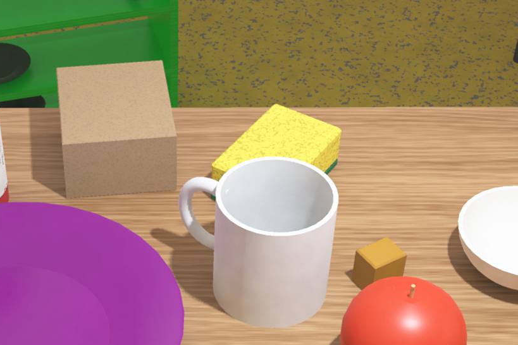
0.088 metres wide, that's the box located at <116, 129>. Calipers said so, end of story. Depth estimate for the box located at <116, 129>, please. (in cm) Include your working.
Real span ≈ 8.8 cm, as given
Endpoints: (61, 133), (174, 124)
Apparent span = √((174 − 61)² + (133 − 124)²) = 113 px
Focal length ≈ 1170 px
Distance from the camera = focal length × real span / apparent span = 1170 × 8.8 / 113 = 91.1 cm
